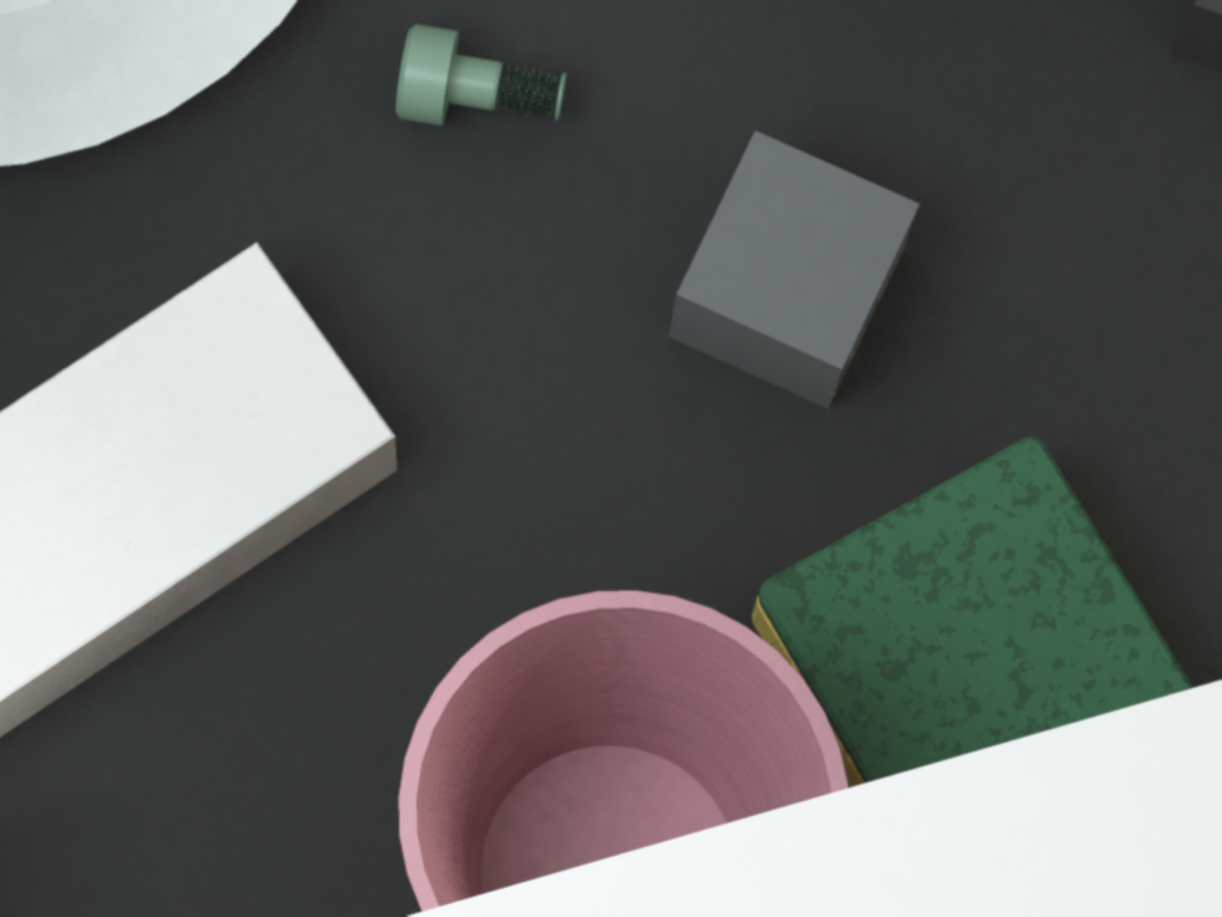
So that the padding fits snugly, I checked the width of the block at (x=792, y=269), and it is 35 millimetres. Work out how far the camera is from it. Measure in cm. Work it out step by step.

Actual span = 3.5 cm, as given
Edges: (707, 230), (875, 307)
Apparent span = √((875 − 707)² + (307 − 230)²) = 185 px
Focal length ≈ 4150 px
Depth = focal length × actual span ÷ apparent span = 4150 × 3.5 ÷ 185 = 78.5 cm
